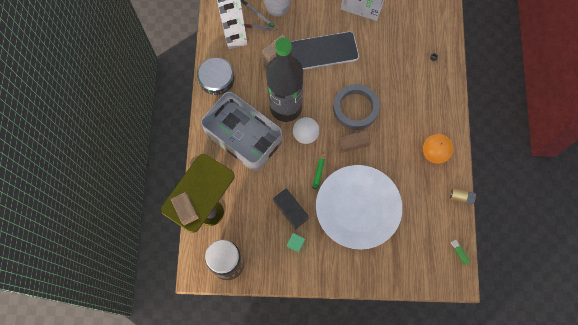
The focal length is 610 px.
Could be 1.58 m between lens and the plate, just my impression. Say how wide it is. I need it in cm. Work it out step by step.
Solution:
Distance ≈ 133.3 cm
Edges: (315, 207), (402, 207)
Span in the image = 402 - 315 = 87 px
True span = distance · span in the image / focal length = 133.3 · 87 / 610 = 19.0 cm
